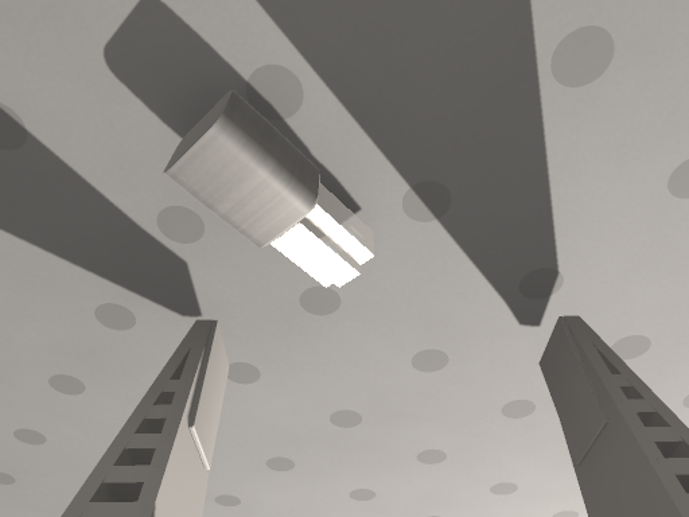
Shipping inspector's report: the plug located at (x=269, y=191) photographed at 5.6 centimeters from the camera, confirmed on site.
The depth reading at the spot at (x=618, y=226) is 7 centimeters.
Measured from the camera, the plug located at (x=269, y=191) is 5.6 centimeters away.
